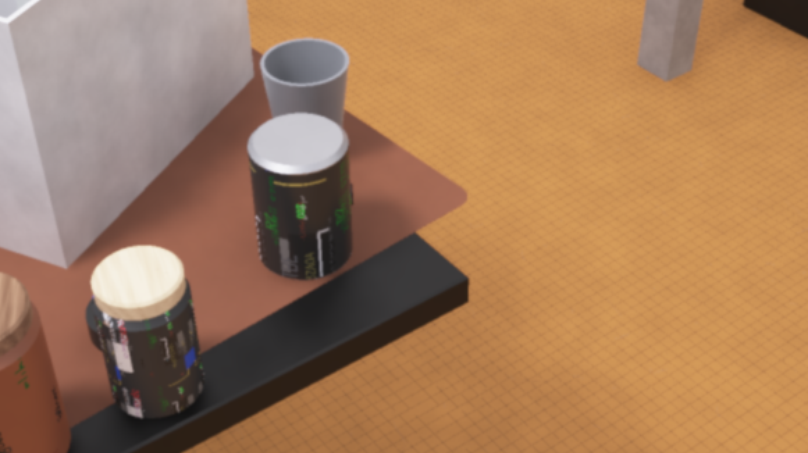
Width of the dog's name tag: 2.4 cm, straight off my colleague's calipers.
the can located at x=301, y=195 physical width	7 cm.
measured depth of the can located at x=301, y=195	87 cm.
